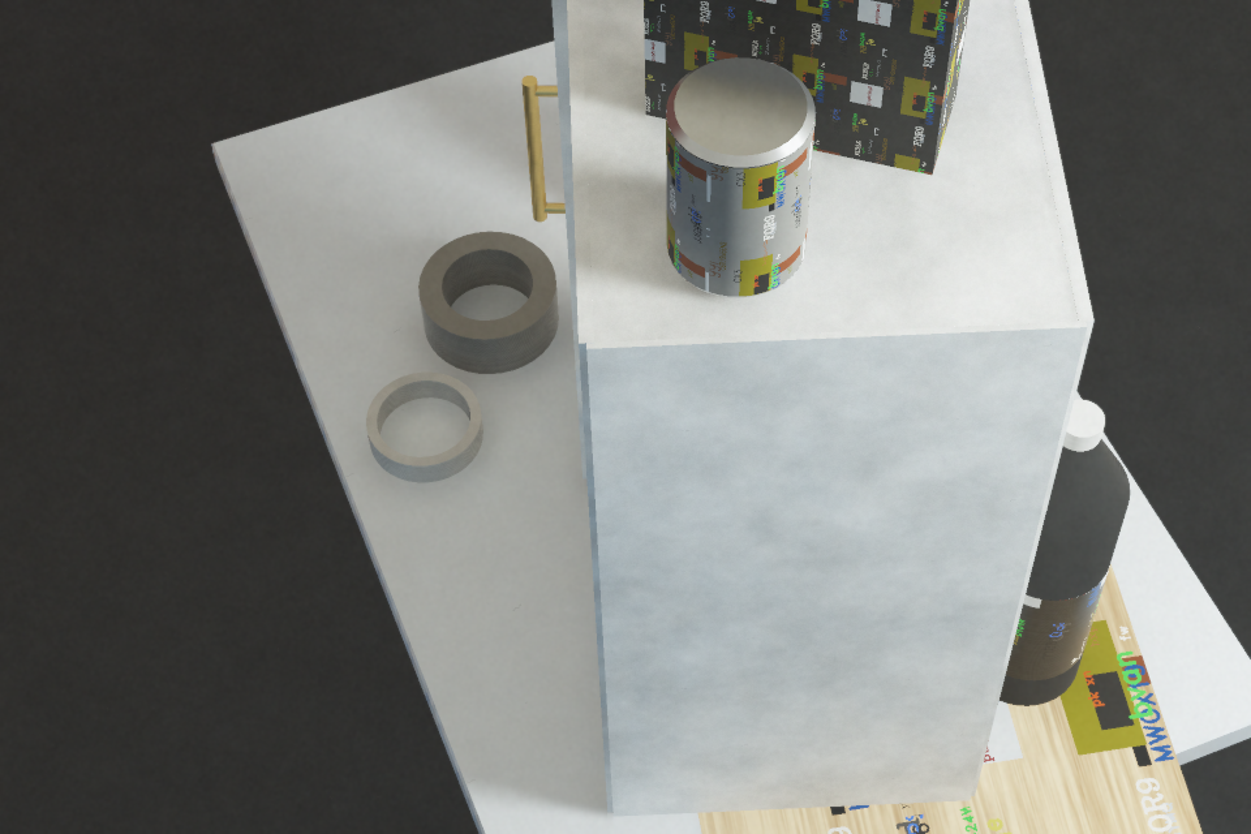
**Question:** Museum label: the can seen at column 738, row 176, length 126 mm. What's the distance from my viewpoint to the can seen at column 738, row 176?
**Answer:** 1078 mm

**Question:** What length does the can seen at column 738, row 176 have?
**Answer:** 126 mm

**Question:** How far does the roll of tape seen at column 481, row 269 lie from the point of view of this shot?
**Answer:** 1876 mm

